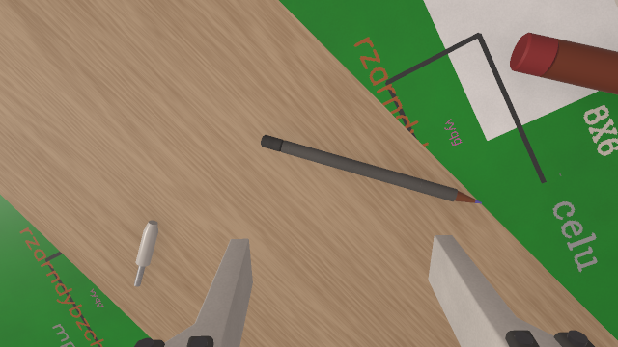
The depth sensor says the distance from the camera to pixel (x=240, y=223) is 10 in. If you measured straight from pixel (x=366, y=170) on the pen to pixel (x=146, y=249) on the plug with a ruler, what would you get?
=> I get 7 in.
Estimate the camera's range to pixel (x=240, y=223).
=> The depth is 10 in.
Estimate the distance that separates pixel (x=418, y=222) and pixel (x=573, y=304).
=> It comes to 4 in.
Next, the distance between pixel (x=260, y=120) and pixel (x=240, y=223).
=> I get 3 in.
